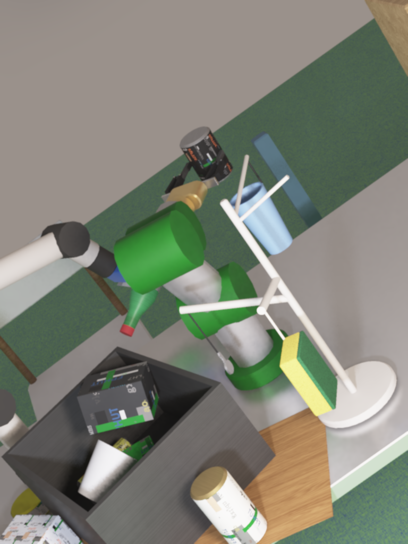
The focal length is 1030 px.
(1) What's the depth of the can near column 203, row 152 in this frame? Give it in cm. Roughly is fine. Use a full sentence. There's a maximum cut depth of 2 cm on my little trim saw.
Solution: The distance from the camera to the can near column 203, row 152 is 217 cm.
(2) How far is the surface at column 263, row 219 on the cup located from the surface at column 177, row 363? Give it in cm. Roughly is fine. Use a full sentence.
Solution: From the surface at column 263, row 219 on the cup to the surface at column 177, row 363 it is 57 cm.
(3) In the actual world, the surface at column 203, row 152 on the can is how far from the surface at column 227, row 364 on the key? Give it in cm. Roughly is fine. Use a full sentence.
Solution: A straight line from the surface at column 203, row 152 on the can to the surface at column 227, row 364 on the key would be 61 cm long.
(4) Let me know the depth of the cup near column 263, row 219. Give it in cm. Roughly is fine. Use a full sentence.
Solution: The camera is separated from the cup near column 263, row 219 by 172 cm.
